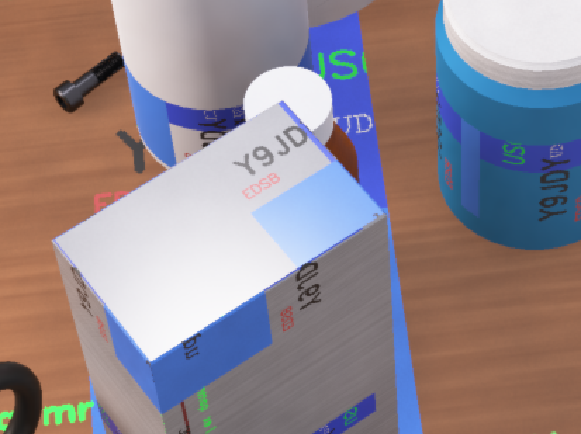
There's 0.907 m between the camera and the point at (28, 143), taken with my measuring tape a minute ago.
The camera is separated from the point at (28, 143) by 0.907 m.
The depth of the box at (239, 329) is 0.684 m.
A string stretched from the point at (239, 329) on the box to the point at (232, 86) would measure 0.168 m.
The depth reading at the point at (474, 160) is 0.823 m.
